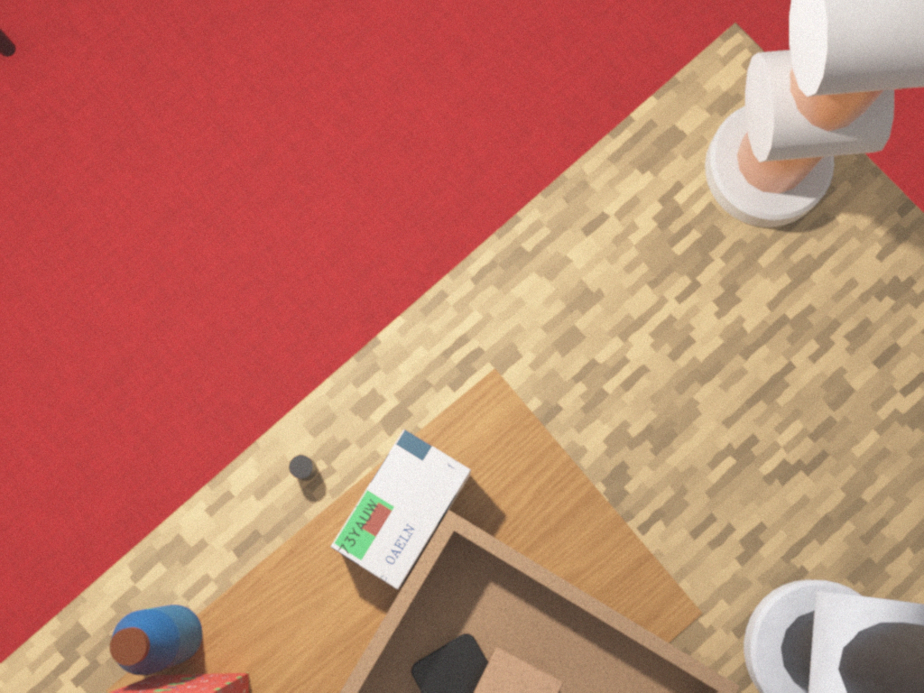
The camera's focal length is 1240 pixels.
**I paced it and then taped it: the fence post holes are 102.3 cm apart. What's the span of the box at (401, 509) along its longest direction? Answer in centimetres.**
12.4 cm

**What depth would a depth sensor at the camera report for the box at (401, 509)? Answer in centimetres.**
112.9 cm

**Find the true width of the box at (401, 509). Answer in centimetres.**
7.3 cm

